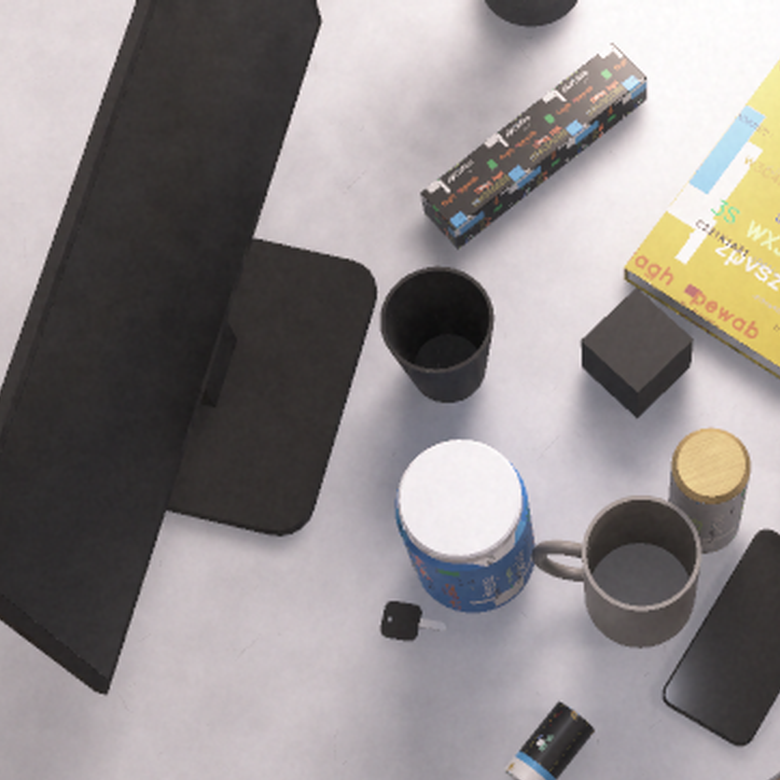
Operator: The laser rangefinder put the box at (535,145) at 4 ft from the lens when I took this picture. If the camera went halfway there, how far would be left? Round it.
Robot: 2 ft
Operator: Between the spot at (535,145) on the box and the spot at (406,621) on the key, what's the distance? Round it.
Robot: ~1 ft
